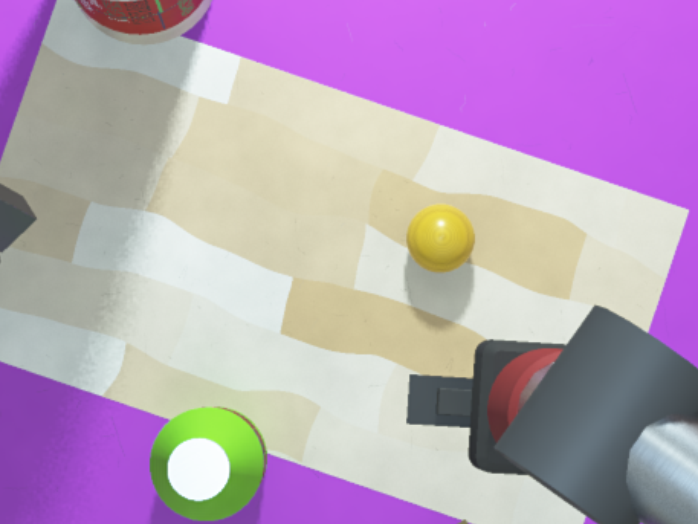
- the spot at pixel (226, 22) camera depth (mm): 1421
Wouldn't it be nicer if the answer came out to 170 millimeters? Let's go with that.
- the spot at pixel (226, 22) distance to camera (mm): 1421
